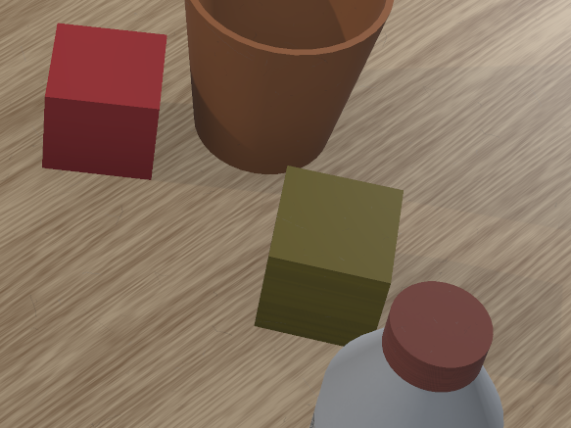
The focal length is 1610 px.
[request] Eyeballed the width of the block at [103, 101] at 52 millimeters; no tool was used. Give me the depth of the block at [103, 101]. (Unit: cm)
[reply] It's about 65.6cm away.
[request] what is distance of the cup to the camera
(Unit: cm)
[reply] 70.5cm, roughly.
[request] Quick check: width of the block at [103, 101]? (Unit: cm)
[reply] Maybe 4.7cm.
